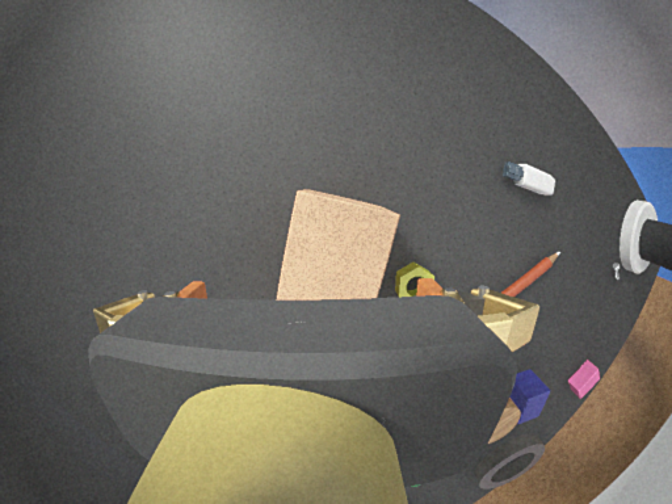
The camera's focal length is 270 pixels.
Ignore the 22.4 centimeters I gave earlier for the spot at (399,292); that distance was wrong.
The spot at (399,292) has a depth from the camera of 18.9 centimeters.
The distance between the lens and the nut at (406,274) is 18.6 centimeters.
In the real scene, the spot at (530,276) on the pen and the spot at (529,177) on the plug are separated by 8.4 centimeters, point to point.
